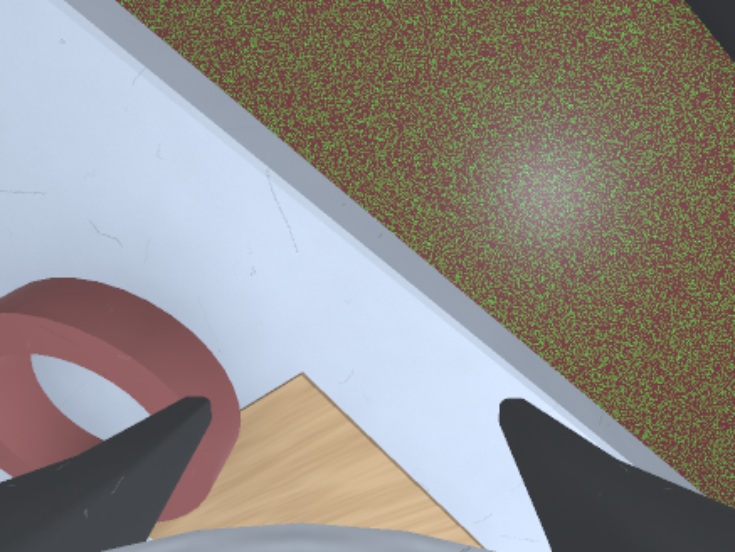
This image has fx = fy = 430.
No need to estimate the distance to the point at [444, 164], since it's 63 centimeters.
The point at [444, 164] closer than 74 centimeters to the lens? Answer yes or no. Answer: yes
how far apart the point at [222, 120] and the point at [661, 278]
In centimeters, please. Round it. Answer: 73 centimeters
